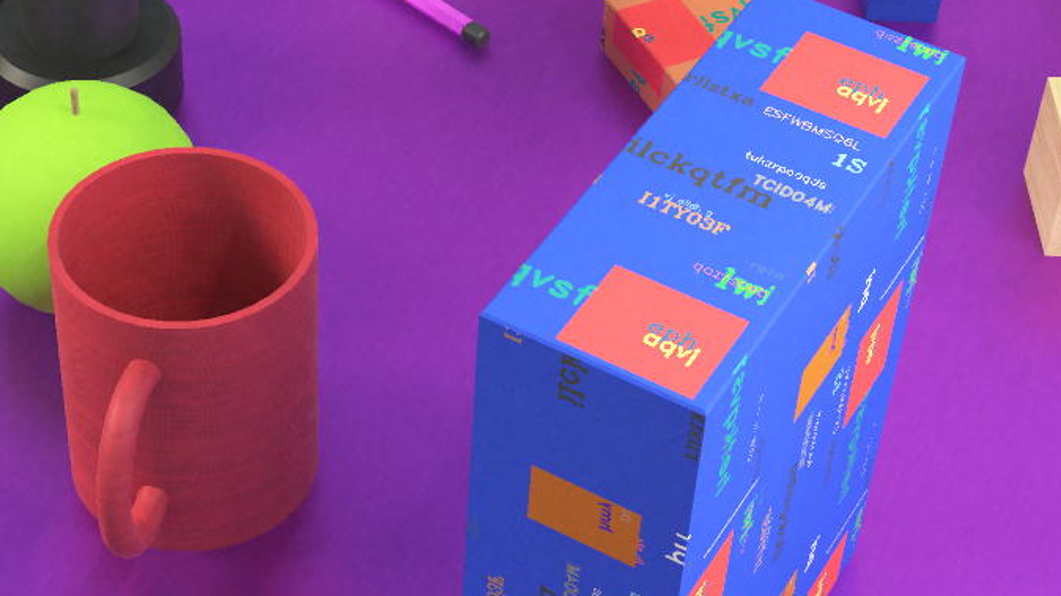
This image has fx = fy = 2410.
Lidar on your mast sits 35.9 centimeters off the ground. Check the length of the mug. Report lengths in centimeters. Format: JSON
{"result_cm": 12.7}
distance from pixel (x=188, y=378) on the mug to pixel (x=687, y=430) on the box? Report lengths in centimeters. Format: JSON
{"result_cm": 21.4}
